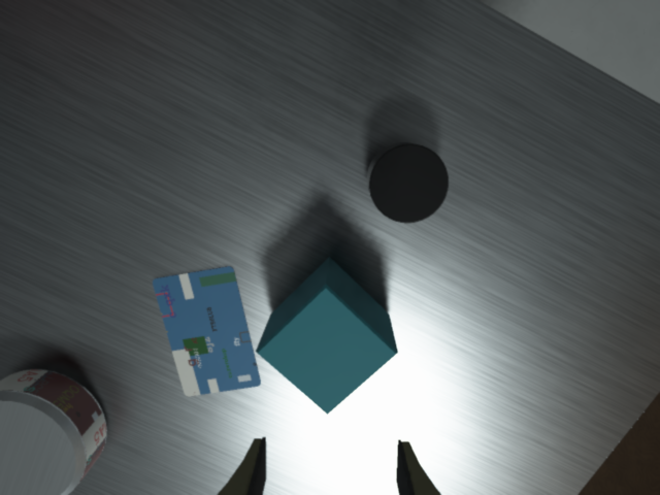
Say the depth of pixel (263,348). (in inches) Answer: 9.6 in
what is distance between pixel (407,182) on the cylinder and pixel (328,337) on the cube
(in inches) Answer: 3.6 in
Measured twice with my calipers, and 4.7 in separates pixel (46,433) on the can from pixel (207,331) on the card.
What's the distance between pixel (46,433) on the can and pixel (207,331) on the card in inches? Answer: 4.7 in
